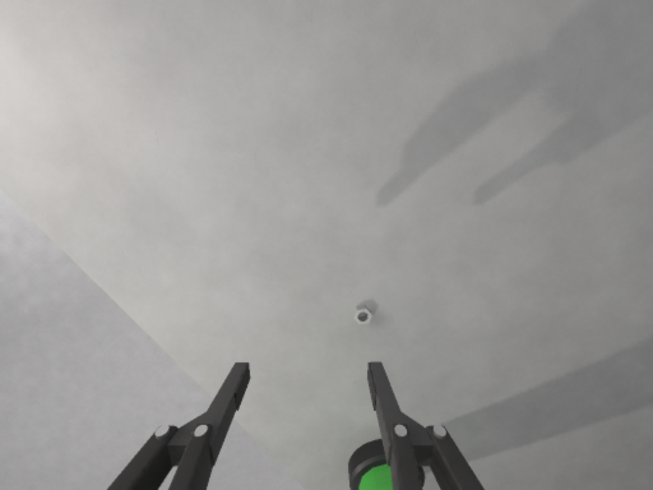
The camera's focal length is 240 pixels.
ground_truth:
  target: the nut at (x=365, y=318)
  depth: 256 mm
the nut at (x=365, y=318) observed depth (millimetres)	256
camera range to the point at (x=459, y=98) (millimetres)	207
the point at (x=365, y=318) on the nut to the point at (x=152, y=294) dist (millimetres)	222
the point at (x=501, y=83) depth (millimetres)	205
